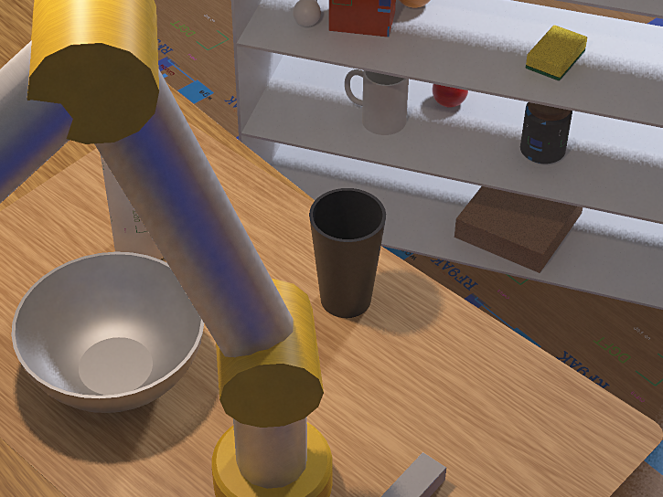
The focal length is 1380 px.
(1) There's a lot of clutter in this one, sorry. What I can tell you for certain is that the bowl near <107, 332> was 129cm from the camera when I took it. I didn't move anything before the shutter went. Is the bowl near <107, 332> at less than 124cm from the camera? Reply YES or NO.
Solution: NO.
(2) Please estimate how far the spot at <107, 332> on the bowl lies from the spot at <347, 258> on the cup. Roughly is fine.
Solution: 24cm.
